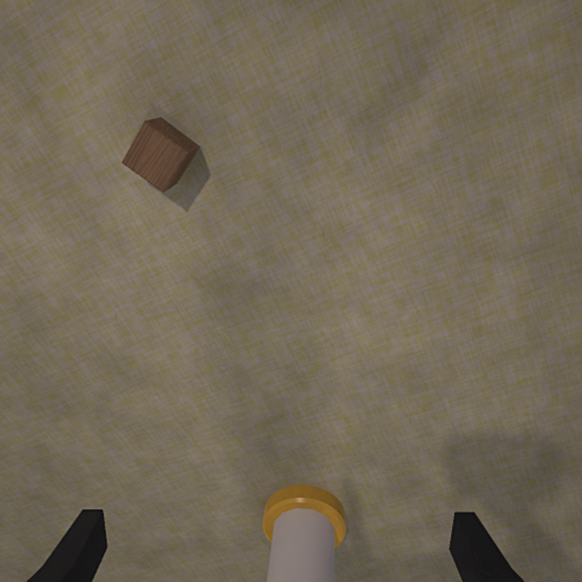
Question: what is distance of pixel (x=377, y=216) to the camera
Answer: Approximately 0.372m.

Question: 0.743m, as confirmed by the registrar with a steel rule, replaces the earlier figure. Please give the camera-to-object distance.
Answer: From what you told me, 0.743m.

